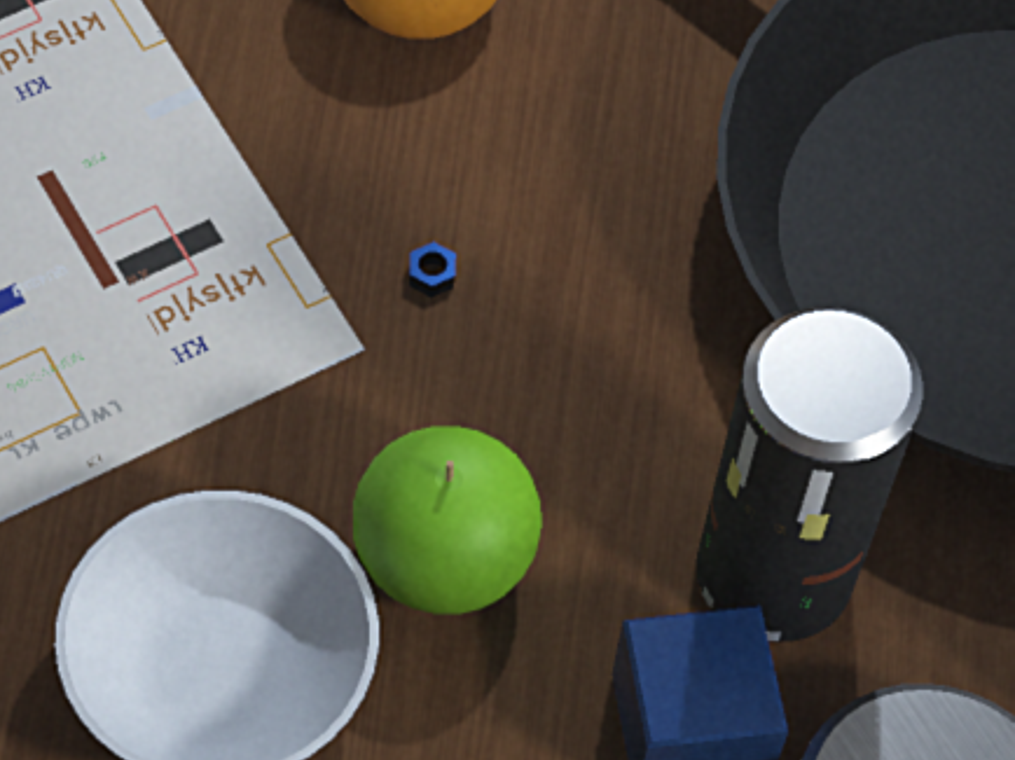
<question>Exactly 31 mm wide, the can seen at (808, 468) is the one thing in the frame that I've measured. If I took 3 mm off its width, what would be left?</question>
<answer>That would be 28 mm.</answer>
